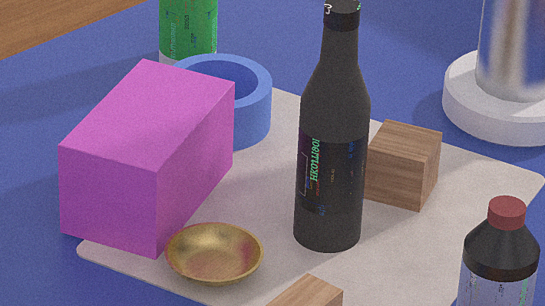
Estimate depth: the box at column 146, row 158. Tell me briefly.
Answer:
The range from the camera to the box at column 146, row 158 is 1.52 meters.
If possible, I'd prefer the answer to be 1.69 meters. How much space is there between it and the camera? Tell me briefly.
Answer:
The distance from the camera to the box at column 146, row 158 is 1.52 meters.
